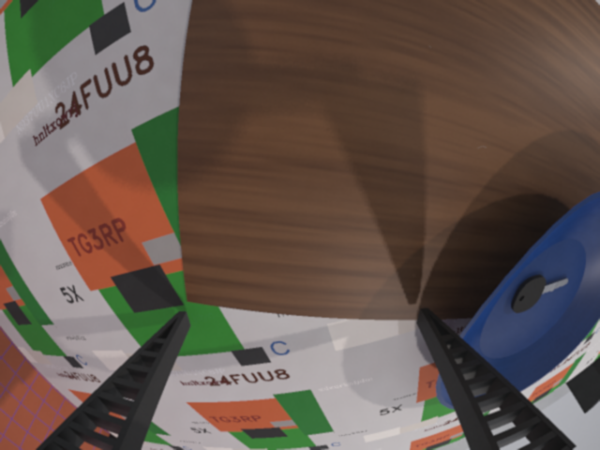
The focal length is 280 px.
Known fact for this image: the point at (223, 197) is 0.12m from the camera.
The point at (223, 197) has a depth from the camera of 0.12m.
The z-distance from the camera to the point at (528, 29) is 0.081m.
